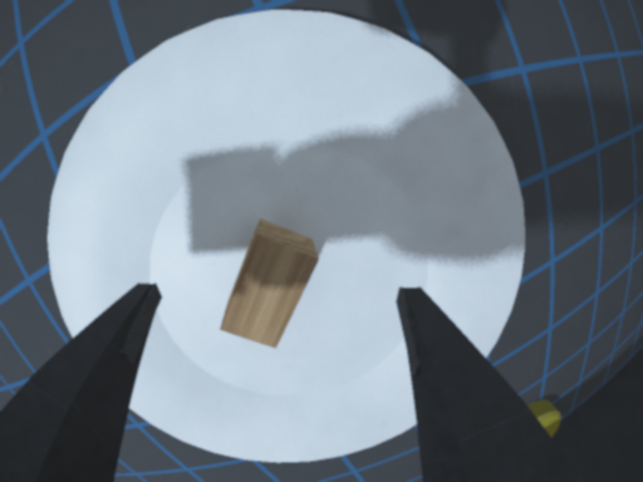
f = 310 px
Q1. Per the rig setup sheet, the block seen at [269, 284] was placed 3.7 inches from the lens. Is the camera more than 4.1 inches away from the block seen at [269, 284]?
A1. no

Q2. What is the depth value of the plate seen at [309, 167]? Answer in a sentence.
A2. Relative to the camera, the plate seen at [309, 167] sits at a depth of 4.1 inches.

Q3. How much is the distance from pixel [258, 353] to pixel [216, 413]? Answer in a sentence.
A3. A straight line from pixel [258, 353] to pixel [216, 413] would be 1.6 inches long.

